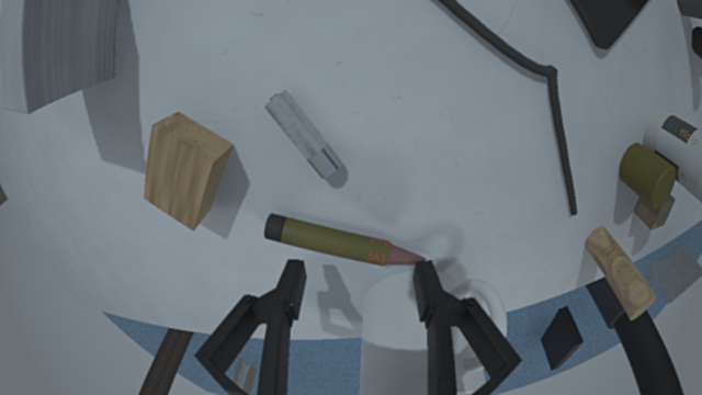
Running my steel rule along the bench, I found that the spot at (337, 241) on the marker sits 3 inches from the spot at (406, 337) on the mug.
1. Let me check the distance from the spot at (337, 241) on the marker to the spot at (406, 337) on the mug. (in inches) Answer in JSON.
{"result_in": 3}
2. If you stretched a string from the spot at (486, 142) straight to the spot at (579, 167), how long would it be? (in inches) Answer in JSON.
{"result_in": 3.3}
